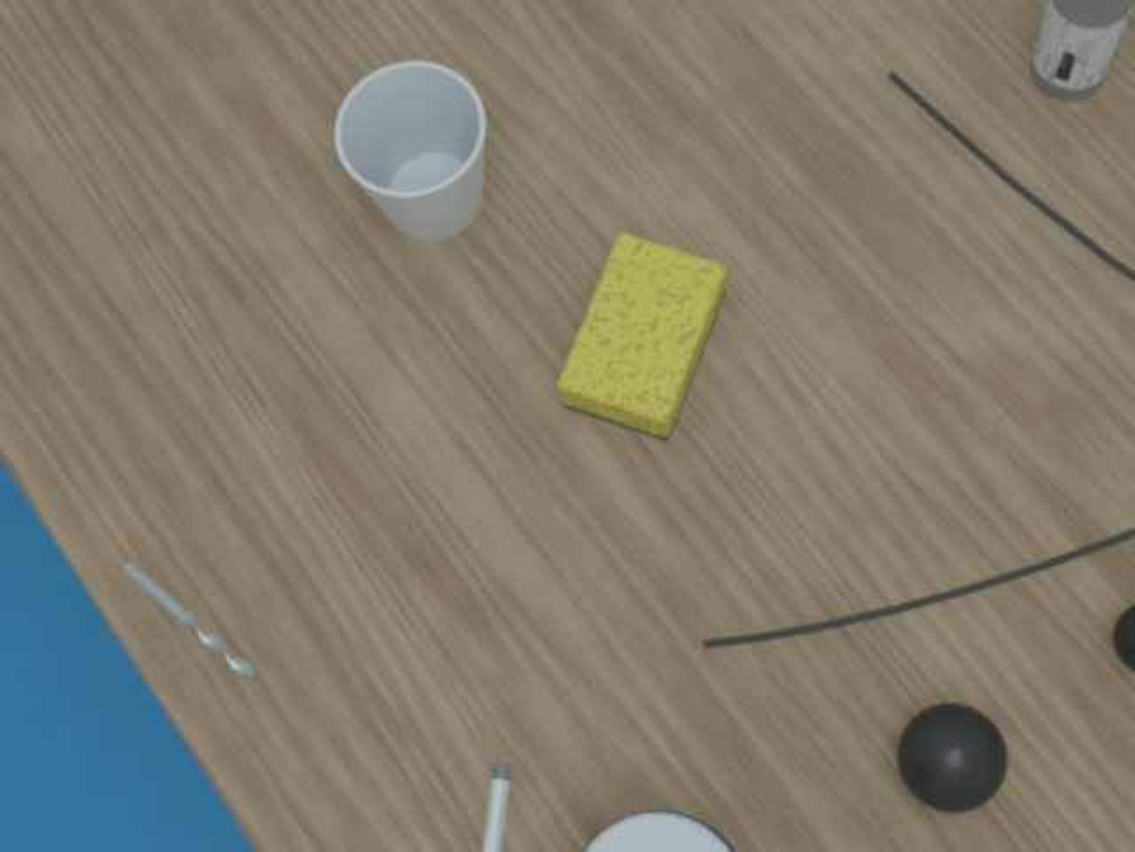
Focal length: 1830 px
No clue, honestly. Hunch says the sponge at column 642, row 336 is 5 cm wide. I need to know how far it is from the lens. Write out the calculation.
True size: about 6.8 cm
Edges: (588, 314), (699, 357)
Size in the image = sqrt((699 - 588)^2 + (357 - 314)^2) = 119 px
Depth = focal length * true size / size in the image = 1830 * 6.8 / 119 = 104.6 cm
